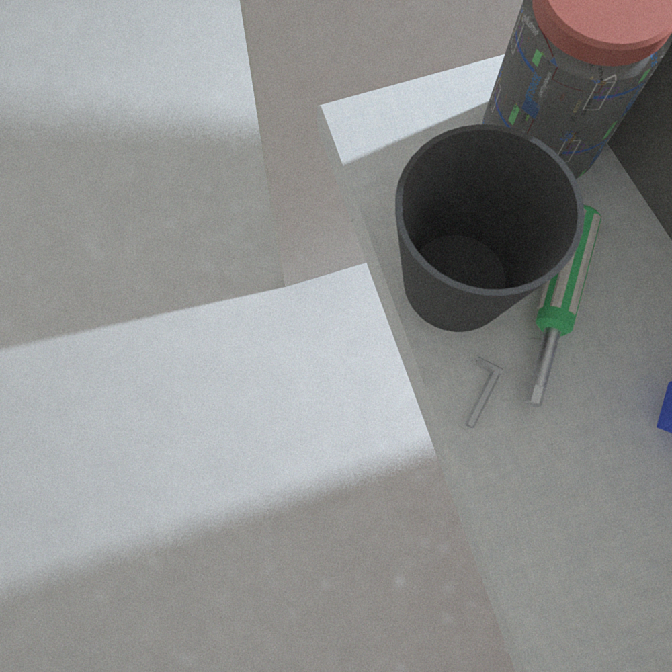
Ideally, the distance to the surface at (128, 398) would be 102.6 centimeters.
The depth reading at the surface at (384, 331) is 117.8 centimeters.
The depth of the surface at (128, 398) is 114.1 centimeters.
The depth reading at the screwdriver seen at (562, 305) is 41.4 centimeters.
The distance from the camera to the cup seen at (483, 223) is 42.8 centimeters.
